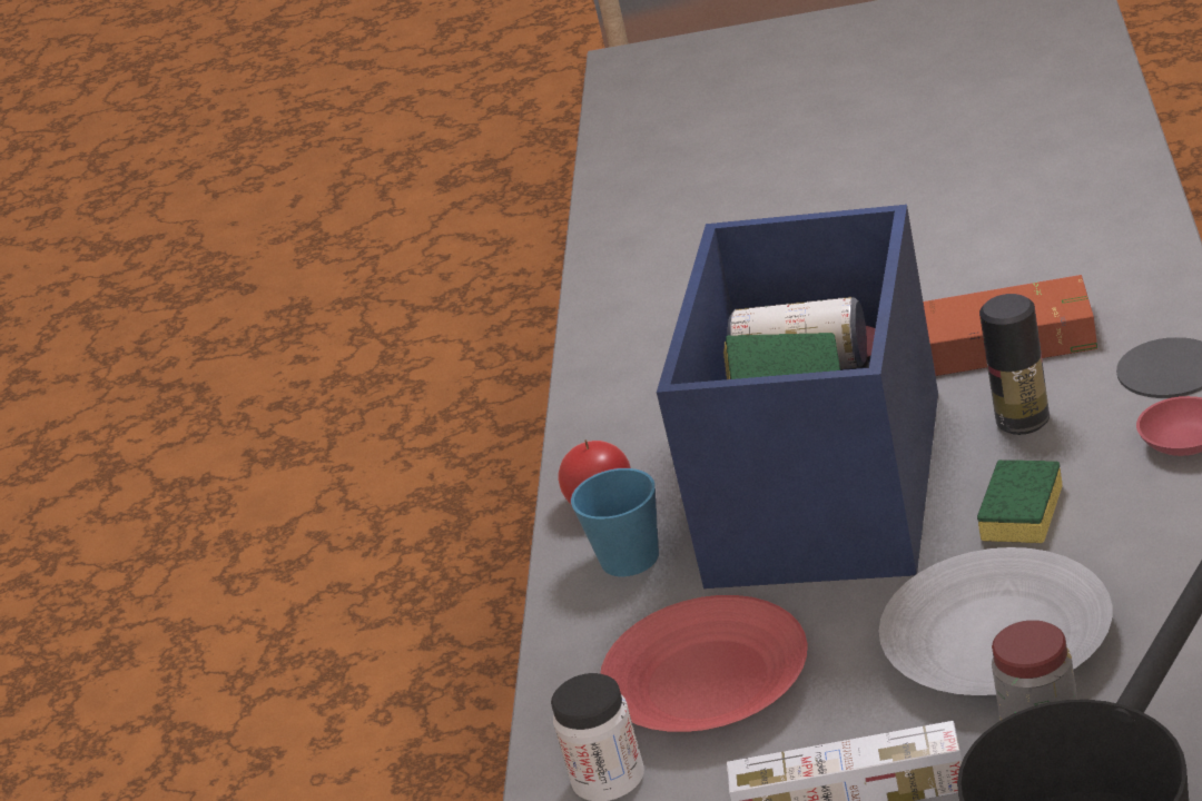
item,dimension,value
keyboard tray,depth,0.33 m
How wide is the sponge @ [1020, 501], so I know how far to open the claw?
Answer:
0.07 m
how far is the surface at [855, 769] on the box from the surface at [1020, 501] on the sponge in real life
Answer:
0.39 m
